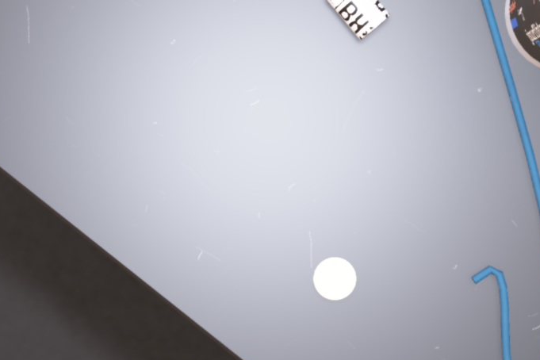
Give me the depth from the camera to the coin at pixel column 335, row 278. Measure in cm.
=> 92.5
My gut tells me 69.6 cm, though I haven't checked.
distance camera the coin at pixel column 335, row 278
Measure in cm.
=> 92.5
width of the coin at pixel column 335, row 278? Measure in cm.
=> 2.3
